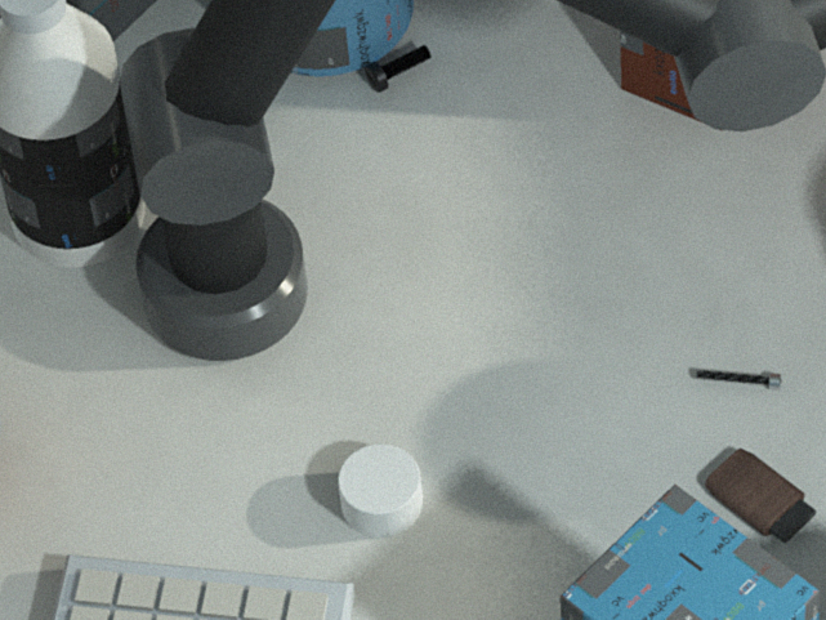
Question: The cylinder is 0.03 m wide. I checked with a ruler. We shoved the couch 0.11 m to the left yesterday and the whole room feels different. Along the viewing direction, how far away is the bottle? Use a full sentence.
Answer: The distance between the lens and the bottle is 1.39 m.

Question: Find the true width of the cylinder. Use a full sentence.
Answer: The true width of the cylinder is 0.03 m.

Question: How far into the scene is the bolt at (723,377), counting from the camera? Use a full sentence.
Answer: The bolt at (723,377) sits 1.41 m from the camera.

